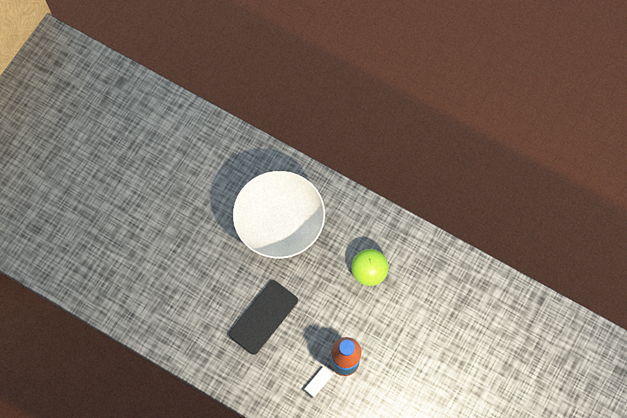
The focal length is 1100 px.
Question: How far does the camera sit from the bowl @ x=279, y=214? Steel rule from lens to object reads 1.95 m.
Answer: 1.95 m.

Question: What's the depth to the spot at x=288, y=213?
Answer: 1.95 m.

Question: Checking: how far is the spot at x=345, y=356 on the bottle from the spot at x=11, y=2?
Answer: 0.86 m.

